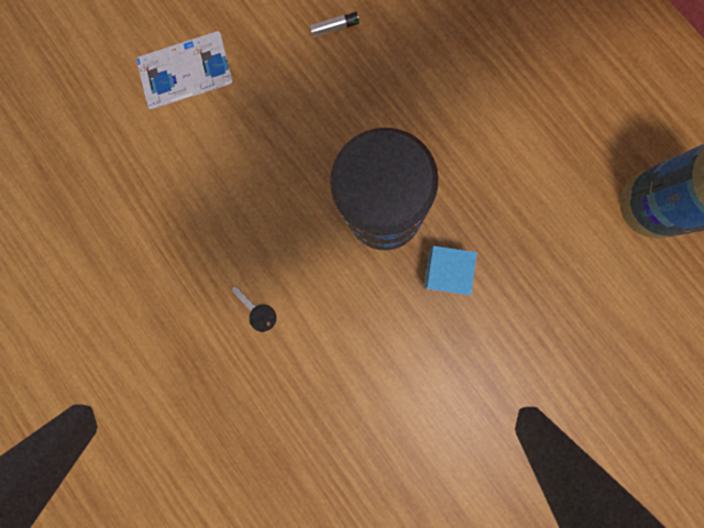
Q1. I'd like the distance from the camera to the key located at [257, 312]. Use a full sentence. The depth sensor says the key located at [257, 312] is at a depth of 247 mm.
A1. The key located at [257, 312] has a depth from the camera of 247 mm.

